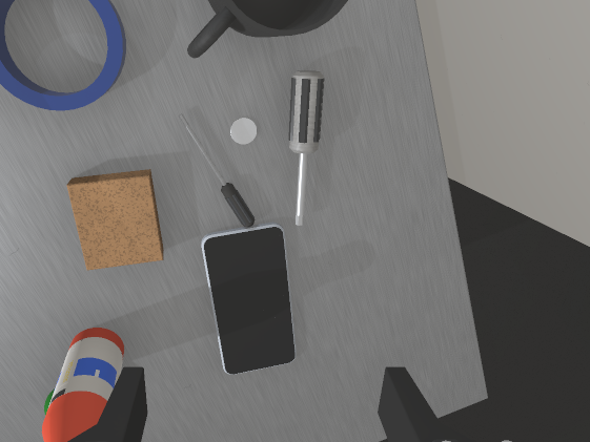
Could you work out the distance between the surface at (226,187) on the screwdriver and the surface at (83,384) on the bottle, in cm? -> 19.7 cm.
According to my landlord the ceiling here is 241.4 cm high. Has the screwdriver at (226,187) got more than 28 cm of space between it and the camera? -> Yep.
